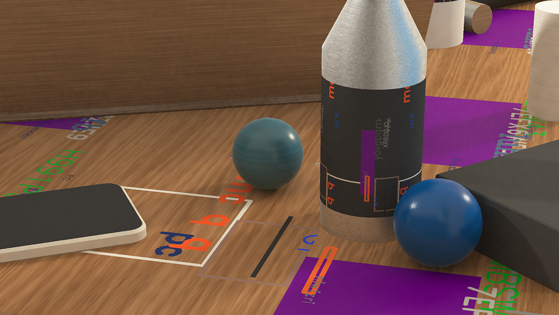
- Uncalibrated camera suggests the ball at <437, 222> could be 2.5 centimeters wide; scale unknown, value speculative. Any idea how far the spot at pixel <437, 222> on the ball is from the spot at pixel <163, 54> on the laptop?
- 28.8 centimeters
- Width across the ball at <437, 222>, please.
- 4.4 centimeters
